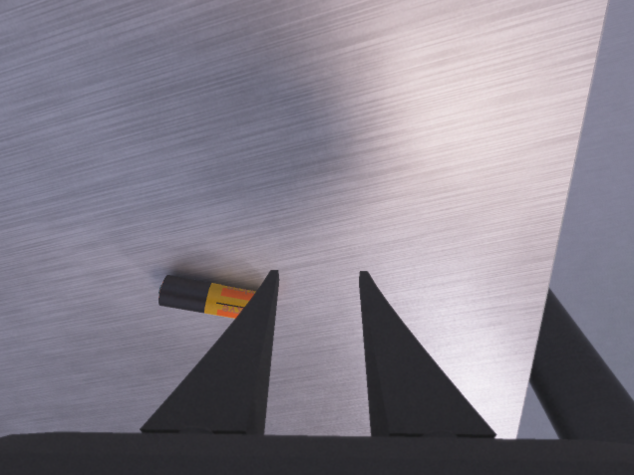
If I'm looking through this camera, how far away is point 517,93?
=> 12 centimeters.
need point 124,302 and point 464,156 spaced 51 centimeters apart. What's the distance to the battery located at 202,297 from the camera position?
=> 16 centimeters.
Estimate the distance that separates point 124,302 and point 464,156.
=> 17 centimeters.
